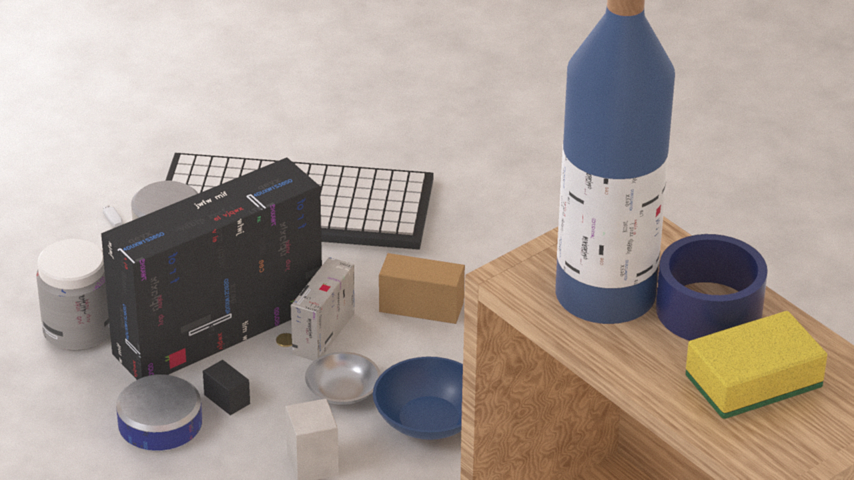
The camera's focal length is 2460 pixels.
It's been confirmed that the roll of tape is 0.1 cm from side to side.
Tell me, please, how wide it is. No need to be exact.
Roughly 0.1 metres. The 0.1 cm figure must have the wrong number or unit.
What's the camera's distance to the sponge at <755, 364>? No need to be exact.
2 metres
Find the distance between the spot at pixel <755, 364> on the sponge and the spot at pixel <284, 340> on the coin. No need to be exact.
0.7 metres
